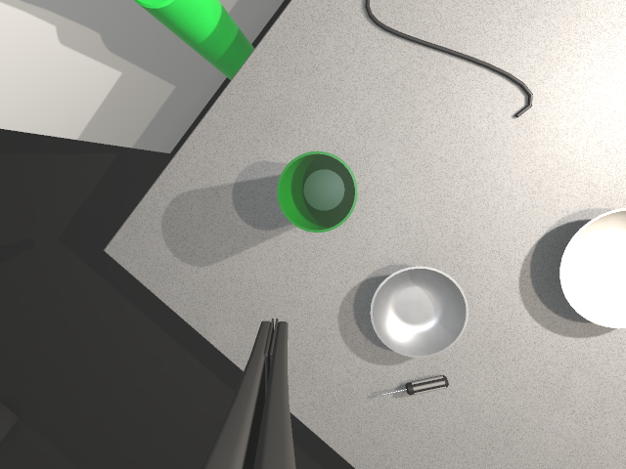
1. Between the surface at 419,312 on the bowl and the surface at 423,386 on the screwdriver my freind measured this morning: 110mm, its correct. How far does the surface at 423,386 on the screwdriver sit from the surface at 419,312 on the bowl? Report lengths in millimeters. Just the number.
110
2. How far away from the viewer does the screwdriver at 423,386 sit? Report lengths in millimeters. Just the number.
526
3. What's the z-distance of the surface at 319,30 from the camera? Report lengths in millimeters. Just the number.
485
